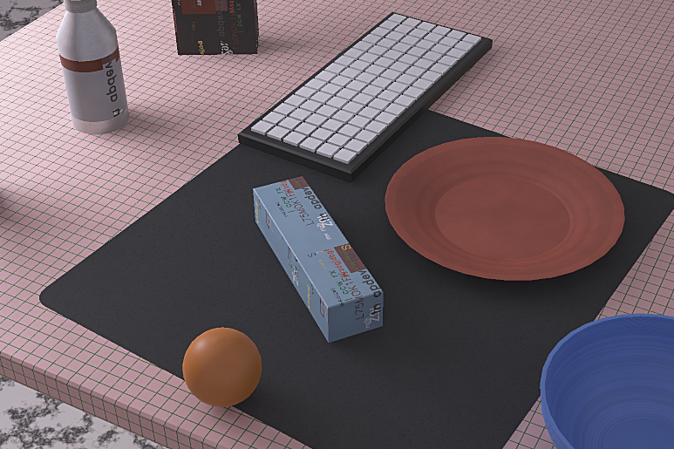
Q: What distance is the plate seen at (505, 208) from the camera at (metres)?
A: About 0.959m.
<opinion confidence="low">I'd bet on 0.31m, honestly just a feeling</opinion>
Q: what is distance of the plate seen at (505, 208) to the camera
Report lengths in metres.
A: Around 0.959m.
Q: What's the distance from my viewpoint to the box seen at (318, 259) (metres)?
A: I'd estimate 0.855m.
